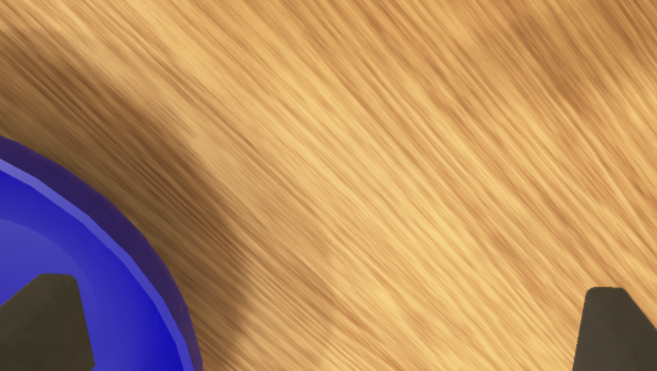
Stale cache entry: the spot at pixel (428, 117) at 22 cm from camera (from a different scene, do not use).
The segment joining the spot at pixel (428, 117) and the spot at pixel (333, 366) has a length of 11.1 cm.
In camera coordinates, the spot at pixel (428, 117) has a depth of 19.1 cm.
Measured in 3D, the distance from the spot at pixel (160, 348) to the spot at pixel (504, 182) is 14.1 cm.
